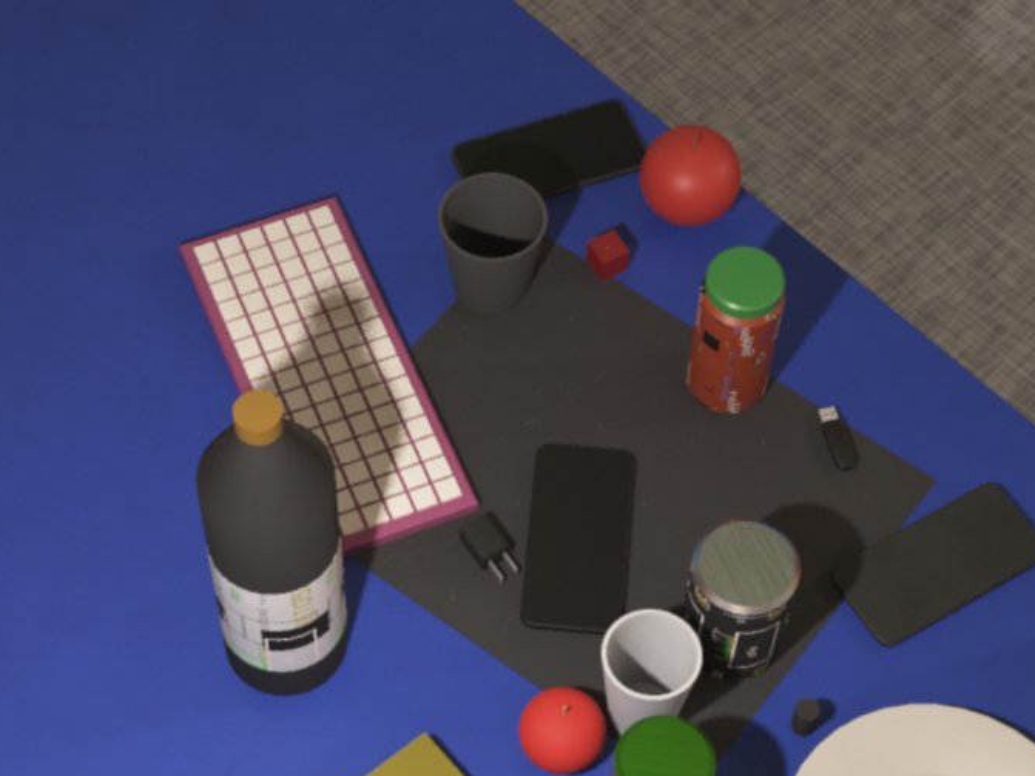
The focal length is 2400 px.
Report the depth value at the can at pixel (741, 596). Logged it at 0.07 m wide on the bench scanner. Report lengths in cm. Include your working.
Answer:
True span ≈ 7.0 cm (given)
Edges: (687, 589), (790, 609)
Span in the image = √((790 - 687)² + (609 - 589)²) = 105 px
Depth = focal length · true span / span in the image = 2400 · 7.0 / 105 = 160.0 cm
